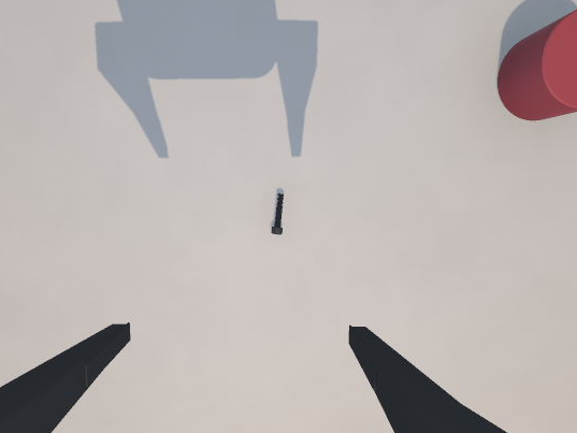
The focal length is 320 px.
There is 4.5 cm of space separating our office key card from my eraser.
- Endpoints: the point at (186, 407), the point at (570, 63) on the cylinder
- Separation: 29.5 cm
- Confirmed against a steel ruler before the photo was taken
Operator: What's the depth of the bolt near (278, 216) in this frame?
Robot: about 19.9 cm
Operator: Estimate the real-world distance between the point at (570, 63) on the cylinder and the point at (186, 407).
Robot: 29.5 cm
